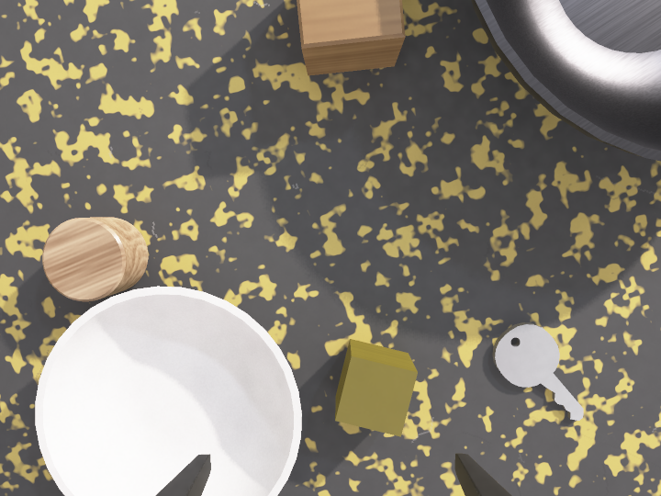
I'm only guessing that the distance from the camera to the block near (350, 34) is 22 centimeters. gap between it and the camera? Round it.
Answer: Approximately 17 centimeters.
